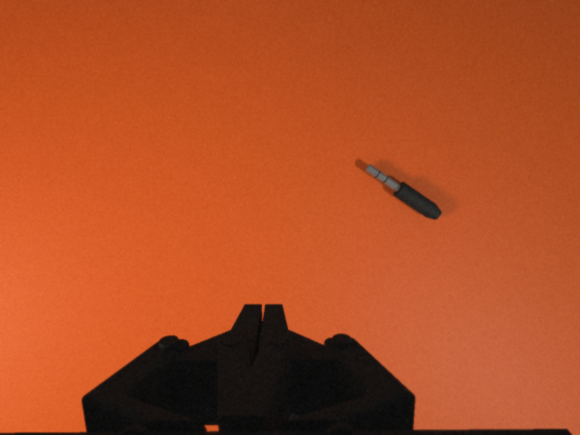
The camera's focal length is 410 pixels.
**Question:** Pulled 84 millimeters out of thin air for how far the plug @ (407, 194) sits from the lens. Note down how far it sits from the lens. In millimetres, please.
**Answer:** 308 millimeters.

